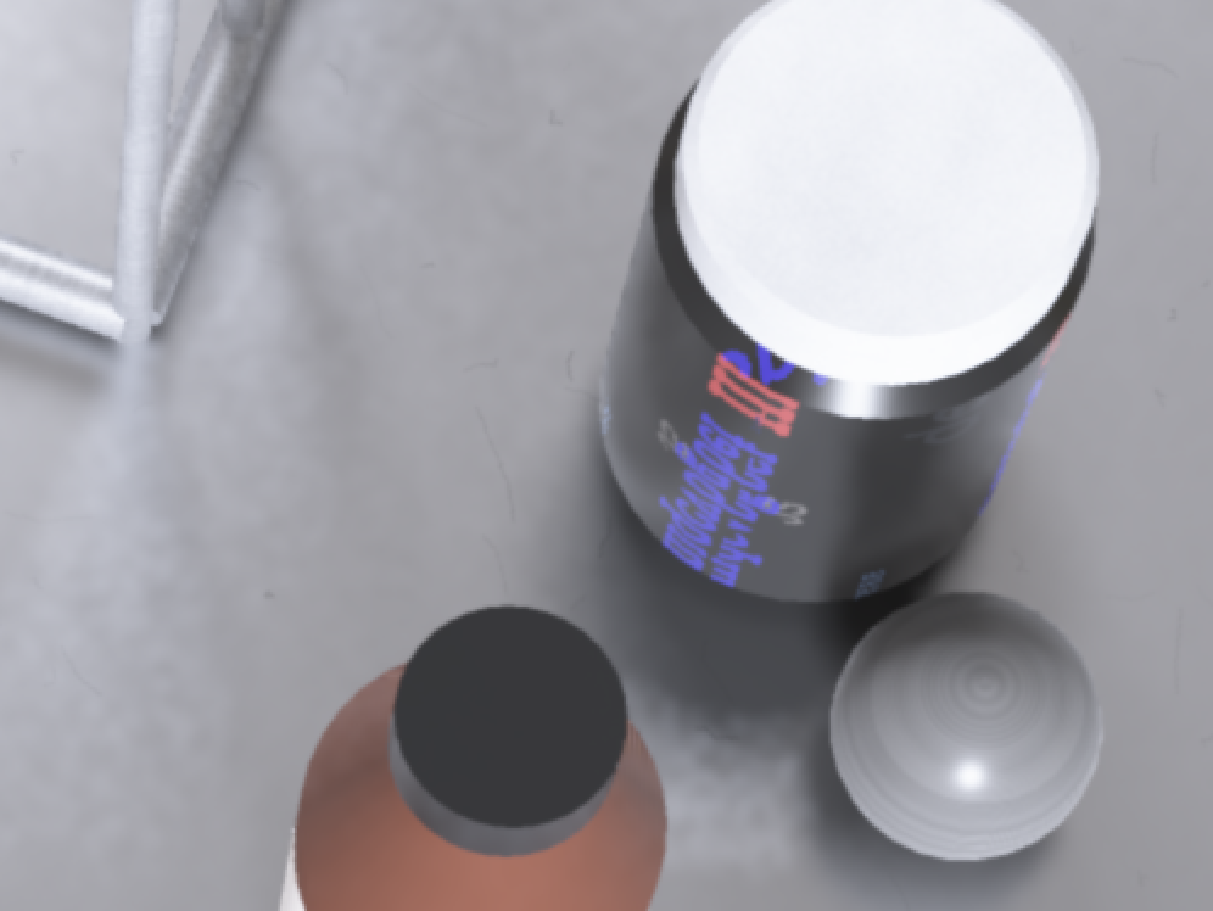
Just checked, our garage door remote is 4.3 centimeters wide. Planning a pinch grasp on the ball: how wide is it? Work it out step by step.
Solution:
Distance from the camera ≈ 102.5 cm
Endpoints: (831, 725), (1099, 725)
Apparent span = 1099 - 831 = 268 px
Focal length ≈ 6990 px
Actual span = distance from the camera * apparent span / focal length = 102.5 * 268 / 6990 = 3.9 cm
